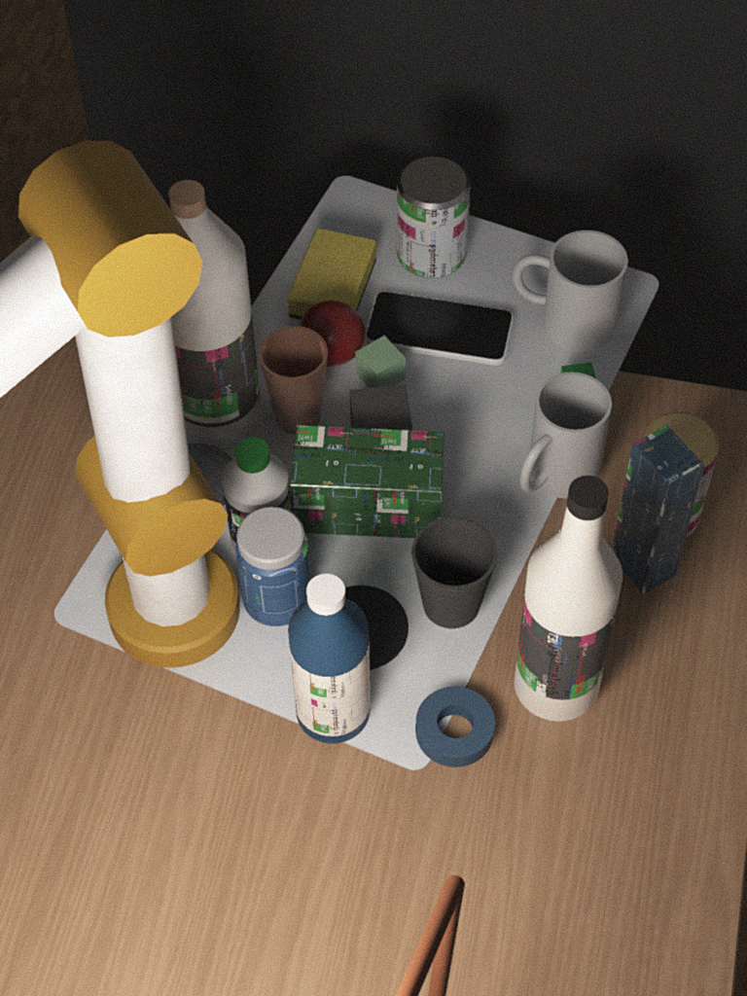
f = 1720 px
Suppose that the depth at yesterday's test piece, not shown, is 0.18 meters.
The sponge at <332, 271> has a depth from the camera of 1.77 meters.
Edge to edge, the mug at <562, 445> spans 0.07 meters.
